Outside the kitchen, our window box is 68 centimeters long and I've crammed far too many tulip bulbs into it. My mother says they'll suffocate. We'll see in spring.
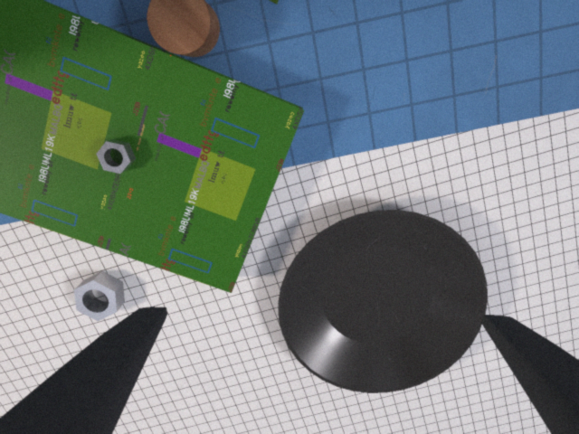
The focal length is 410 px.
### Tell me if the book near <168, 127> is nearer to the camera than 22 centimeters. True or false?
false

